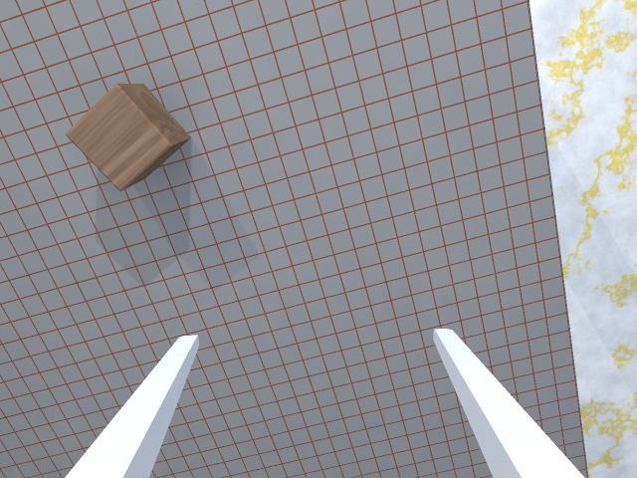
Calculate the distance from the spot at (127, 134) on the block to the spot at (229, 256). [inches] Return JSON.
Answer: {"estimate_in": 3.9}
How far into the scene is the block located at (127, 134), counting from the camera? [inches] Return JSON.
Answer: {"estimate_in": 9.1}
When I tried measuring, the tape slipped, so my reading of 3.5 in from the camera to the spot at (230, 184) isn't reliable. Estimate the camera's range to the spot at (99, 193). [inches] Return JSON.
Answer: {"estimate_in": 11.1}
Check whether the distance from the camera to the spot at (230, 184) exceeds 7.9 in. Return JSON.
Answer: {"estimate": true}
